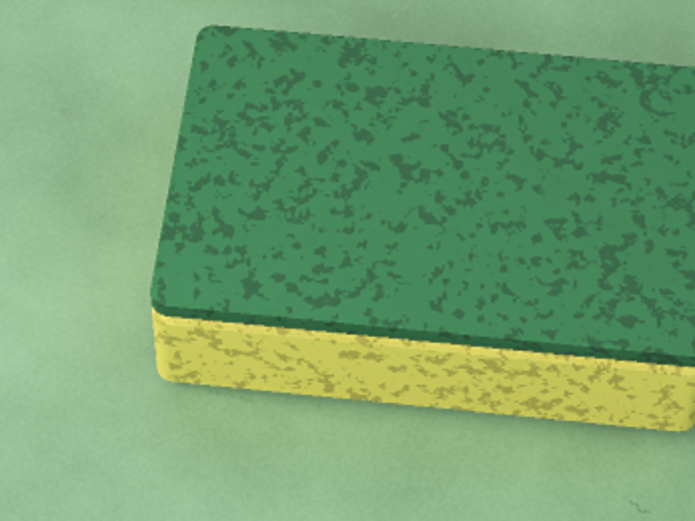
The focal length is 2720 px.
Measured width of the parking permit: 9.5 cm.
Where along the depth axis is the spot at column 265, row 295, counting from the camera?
The camera is 55.5 cm from the spot at column 265, row 295.
